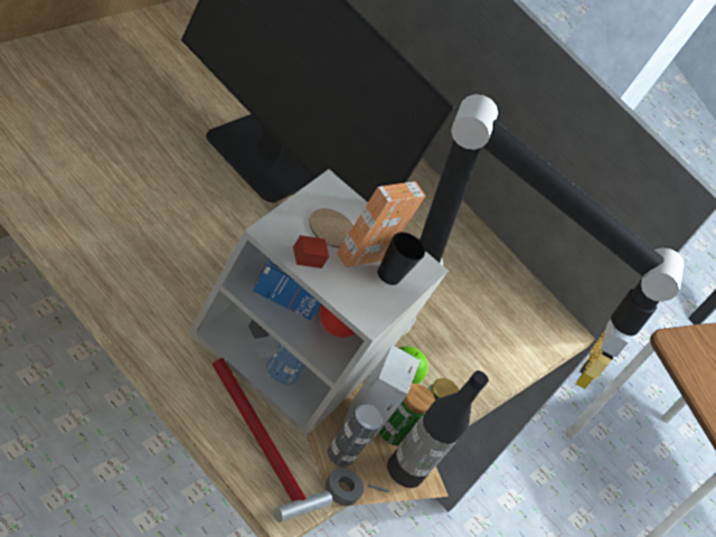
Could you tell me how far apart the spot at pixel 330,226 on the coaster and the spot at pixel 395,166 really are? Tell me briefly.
Around 32 cm, point to point.
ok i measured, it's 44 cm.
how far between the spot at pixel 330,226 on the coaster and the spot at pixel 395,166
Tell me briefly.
It's 44 cm.
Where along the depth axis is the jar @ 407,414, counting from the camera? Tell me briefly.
Depth: 358 cm.
